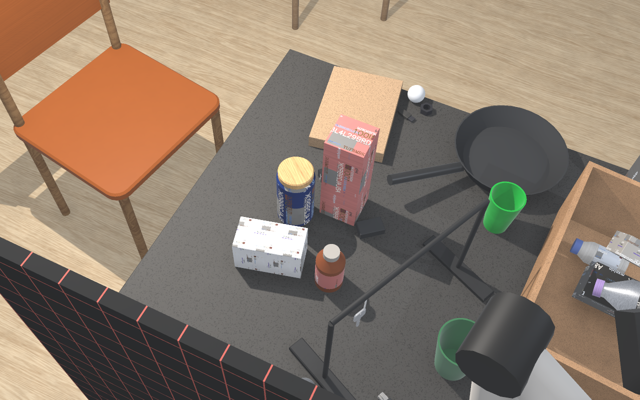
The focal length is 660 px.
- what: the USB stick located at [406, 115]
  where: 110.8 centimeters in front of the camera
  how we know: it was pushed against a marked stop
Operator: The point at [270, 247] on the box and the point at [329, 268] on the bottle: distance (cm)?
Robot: 8.7 centimetres
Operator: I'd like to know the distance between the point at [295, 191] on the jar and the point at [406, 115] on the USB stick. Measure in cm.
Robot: 29.8 centimetres
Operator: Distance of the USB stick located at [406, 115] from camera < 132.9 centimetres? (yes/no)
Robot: yes
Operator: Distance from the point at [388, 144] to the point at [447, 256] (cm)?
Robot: 22.3 centimetres
